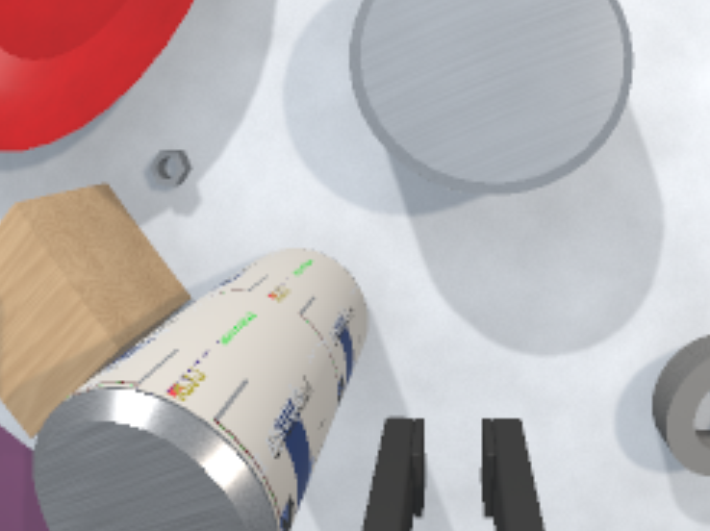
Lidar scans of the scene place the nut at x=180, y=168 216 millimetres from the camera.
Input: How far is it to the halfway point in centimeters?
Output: 10.8 centimetres
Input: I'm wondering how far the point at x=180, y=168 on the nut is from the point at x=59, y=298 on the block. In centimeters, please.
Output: about 6.6 centimetres
